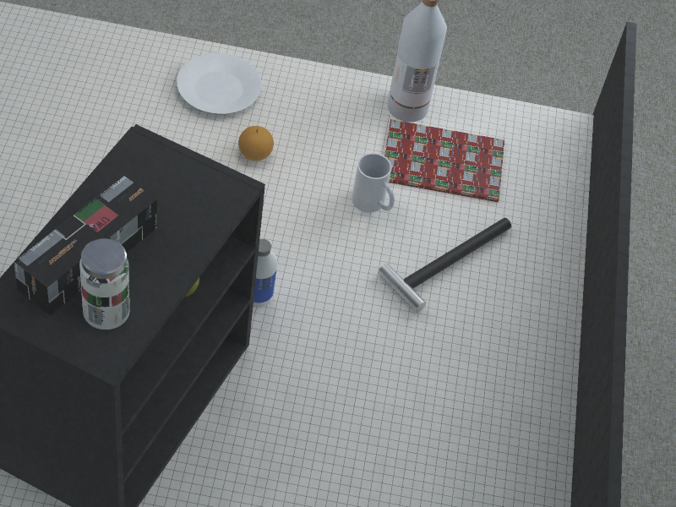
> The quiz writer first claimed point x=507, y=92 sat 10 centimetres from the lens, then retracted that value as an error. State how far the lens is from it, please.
390 centimetres.
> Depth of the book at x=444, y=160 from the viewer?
279 centimetres.
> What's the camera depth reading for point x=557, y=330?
257 centimetres.
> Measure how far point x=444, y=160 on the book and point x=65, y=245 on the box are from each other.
107 centimetres.
